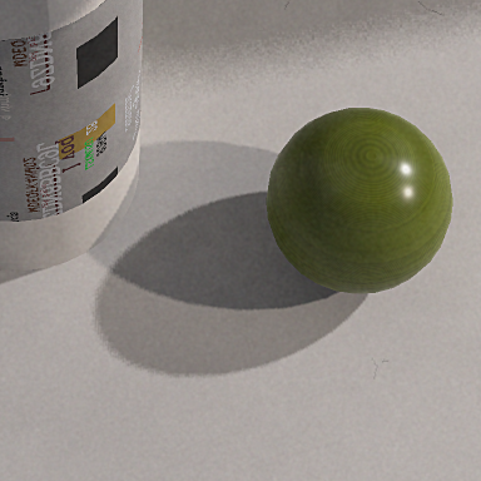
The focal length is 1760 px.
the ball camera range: 23.5 inches
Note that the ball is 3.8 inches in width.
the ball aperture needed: 3.8 inches
